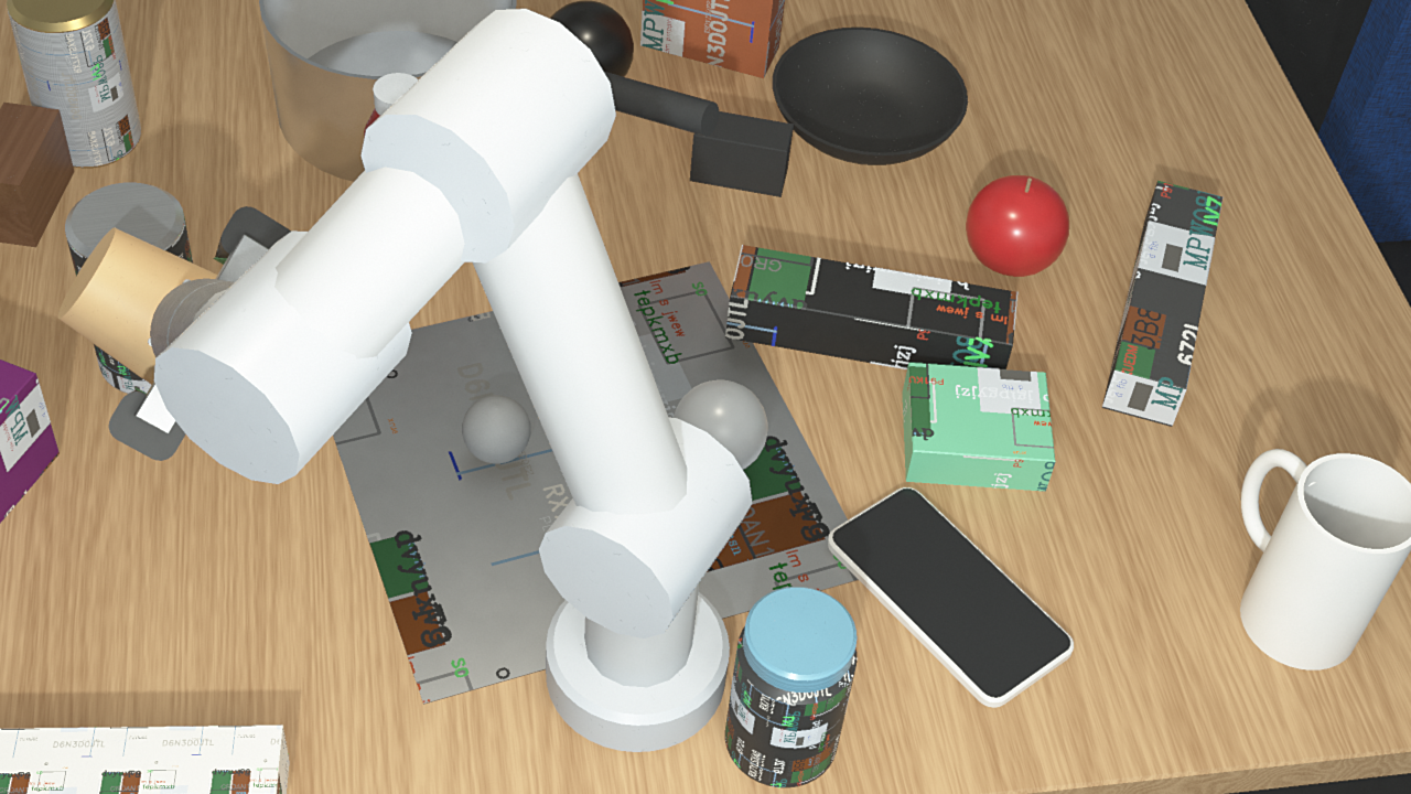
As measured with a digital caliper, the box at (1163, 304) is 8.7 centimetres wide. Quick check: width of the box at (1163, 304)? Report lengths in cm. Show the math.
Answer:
True span = 8.7 cm (your figure)
So the width is 8.7 cm.
